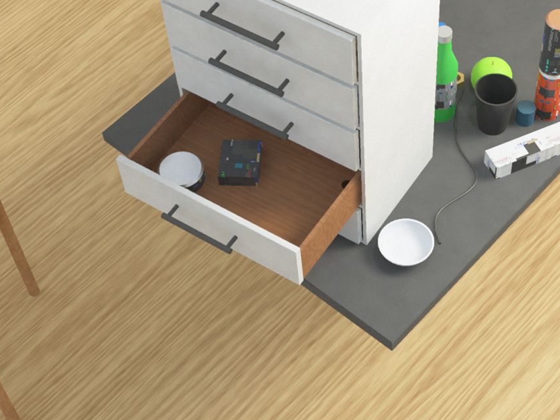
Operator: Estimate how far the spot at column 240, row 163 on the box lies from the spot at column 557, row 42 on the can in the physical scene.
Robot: roughly 0.62m
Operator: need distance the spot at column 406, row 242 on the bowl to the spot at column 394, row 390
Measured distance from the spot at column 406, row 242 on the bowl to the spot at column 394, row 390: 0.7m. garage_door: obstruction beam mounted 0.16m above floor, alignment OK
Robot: 0.7m
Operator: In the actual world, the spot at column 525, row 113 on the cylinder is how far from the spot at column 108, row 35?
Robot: roughly 1.6m
